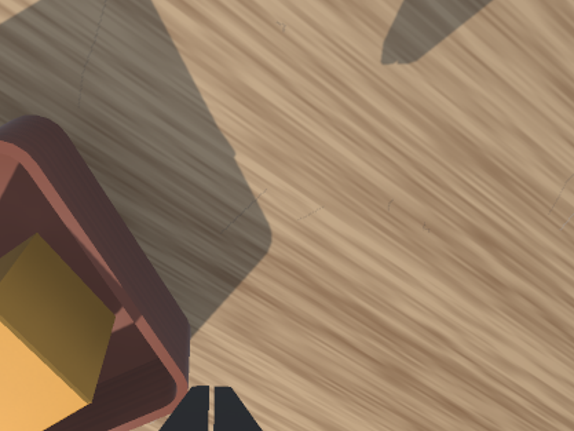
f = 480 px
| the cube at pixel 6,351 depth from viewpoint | 10.4 cm |
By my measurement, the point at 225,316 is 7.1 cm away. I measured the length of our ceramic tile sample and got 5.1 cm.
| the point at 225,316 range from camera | 7.1 cm |
